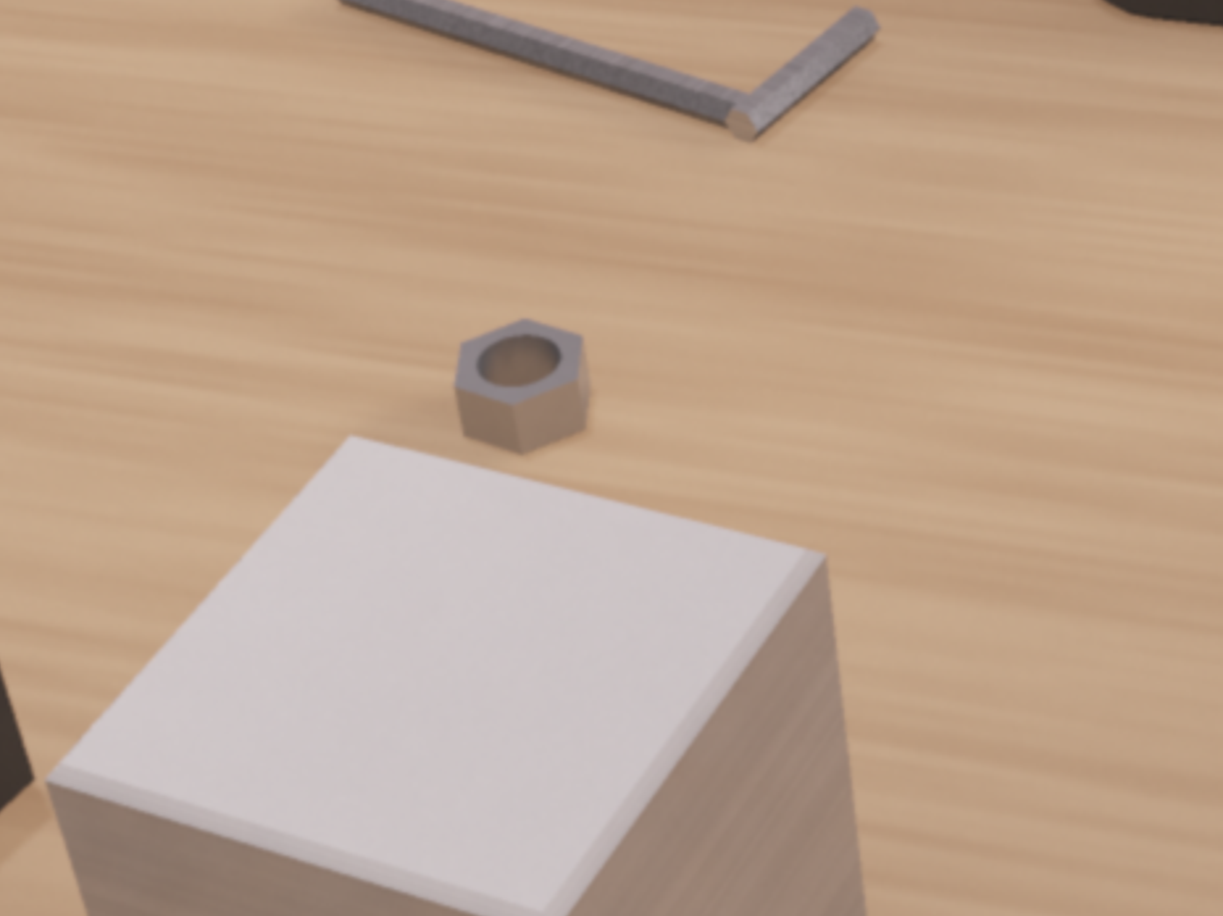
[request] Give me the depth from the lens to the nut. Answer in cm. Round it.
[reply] 38 cm
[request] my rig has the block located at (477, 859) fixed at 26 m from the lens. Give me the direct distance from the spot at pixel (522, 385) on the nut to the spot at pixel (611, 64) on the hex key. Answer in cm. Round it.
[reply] 6 cm
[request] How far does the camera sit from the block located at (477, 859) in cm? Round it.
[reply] I think there's been a mix-up: it looks like 26 cm, not 26 m.
